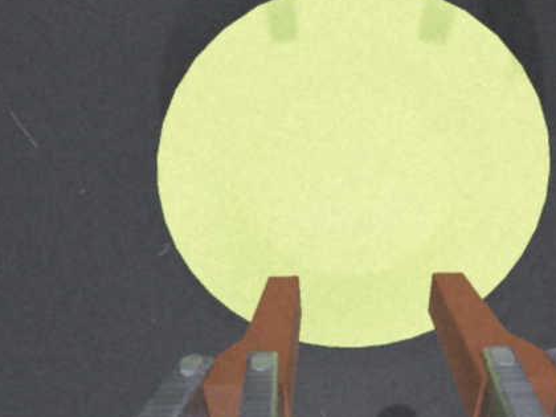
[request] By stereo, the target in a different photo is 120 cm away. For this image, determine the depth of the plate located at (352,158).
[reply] Roughly 16.1 cm from the viewpoint.
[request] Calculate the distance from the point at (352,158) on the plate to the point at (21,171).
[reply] It comes to 15.8 cm.
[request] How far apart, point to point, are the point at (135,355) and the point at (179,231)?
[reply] Estimated: 11.6 cm.
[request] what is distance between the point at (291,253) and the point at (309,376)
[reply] roughly 9.8 cm
